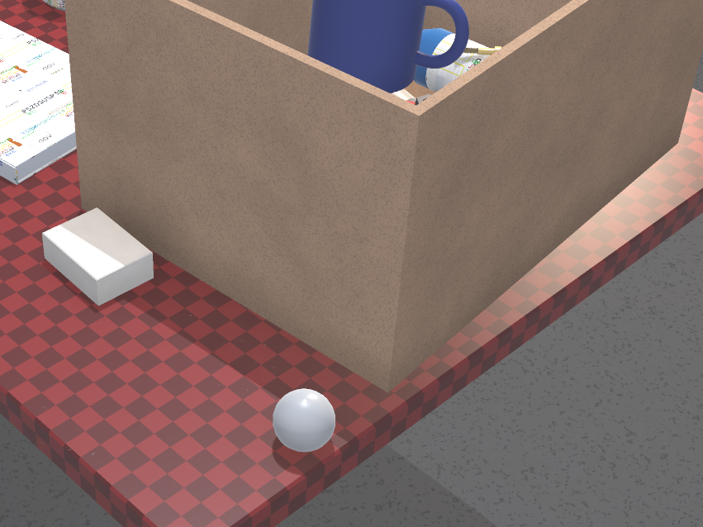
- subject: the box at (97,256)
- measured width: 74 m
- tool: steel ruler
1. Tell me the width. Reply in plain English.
Roughly 74 mm. The 74 m figure must have the wrong number or unit.
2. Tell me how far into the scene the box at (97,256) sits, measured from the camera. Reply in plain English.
About 969 mm from the camera.
